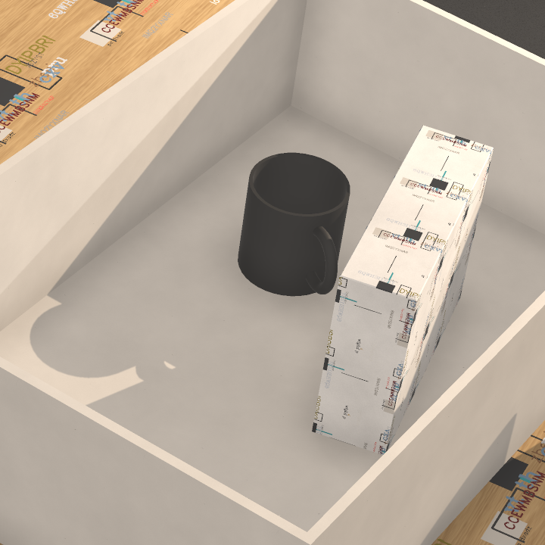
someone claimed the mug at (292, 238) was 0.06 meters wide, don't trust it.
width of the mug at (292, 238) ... 0.08 meters
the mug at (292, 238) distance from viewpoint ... 1.96 meters
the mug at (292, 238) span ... 0.12 meters
